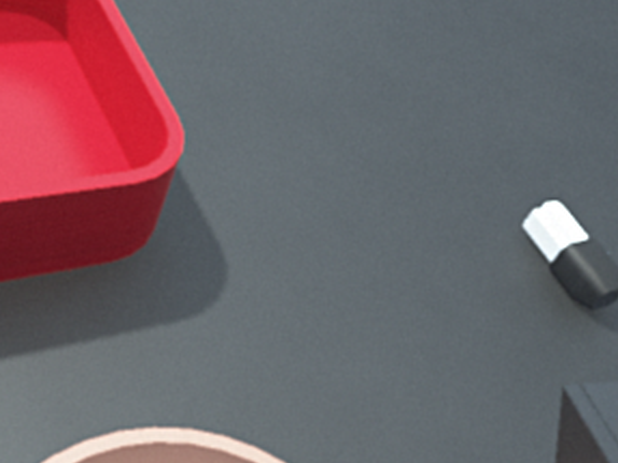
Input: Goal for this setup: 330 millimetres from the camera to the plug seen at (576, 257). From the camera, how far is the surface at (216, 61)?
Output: 323 millimetres
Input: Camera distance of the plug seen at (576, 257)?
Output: 298 millimetres
